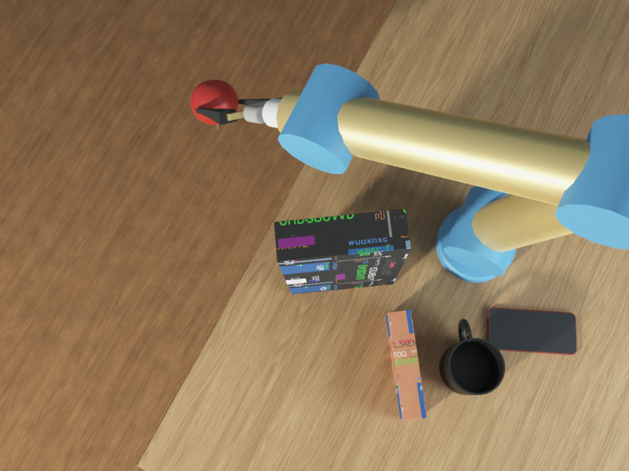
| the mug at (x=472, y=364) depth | 115.6 centimetres. |
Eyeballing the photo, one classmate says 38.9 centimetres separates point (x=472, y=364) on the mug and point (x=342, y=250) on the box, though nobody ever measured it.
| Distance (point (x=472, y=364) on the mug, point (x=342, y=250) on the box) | 40.1 centimetres. |
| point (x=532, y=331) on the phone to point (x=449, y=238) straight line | 23.8 centimetres. |
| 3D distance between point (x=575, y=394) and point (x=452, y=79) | 62.7 centimetres. |
